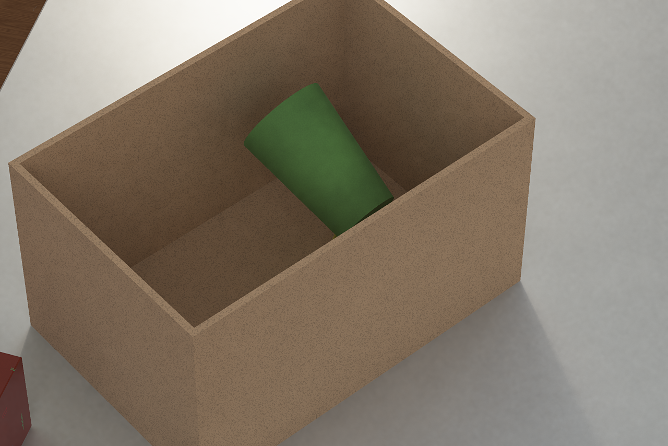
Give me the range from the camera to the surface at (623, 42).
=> 194 cm
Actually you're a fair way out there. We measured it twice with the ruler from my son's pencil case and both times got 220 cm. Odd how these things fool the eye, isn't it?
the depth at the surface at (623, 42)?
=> 220 cm
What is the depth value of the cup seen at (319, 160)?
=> 191 cm
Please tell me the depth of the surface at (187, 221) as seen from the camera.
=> 202 cm
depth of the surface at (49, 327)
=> 194 cm
